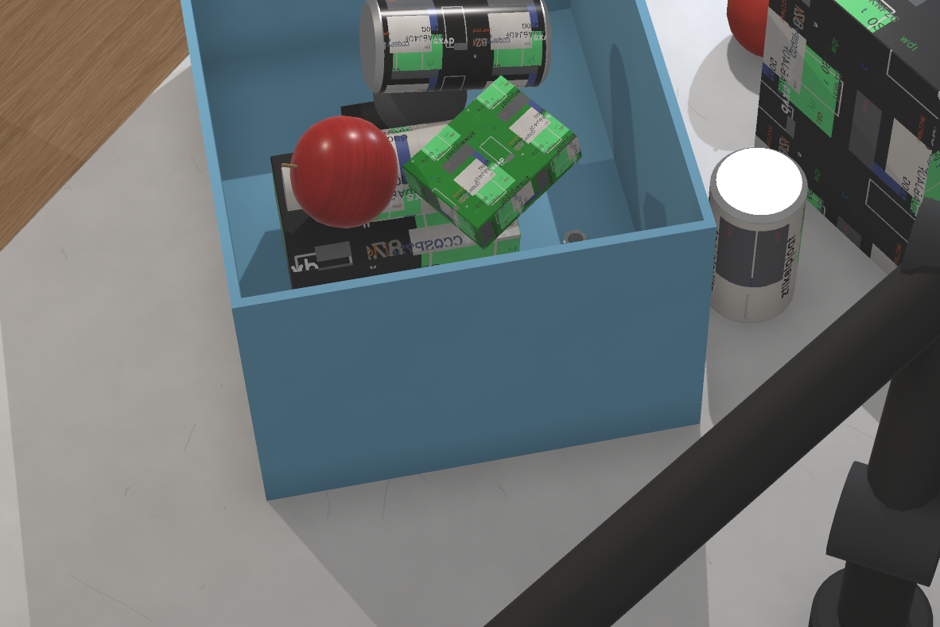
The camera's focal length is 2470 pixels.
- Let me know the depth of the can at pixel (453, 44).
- around 1.66m
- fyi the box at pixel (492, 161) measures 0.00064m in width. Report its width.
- 0.00064m can't be right. It looks like about 0.1m.
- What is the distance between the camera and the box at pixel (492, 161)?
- around 1.62m
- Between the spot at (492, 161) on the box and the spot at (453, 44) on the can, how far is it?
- around 0.1m
